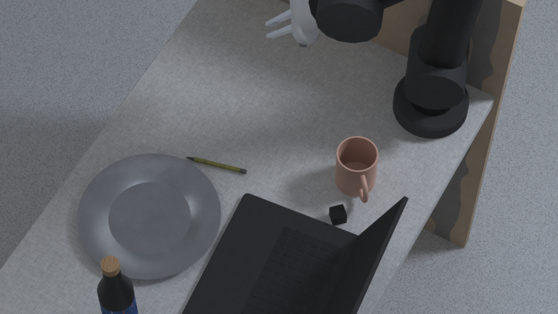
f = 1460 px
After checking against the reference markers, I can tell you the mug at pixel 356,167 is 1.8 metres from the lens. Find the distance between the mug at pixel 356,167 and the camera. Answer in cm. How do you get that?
Depth = 180.0 cm, as given
There's nothing to calculate: the depth is 180.0 cm.
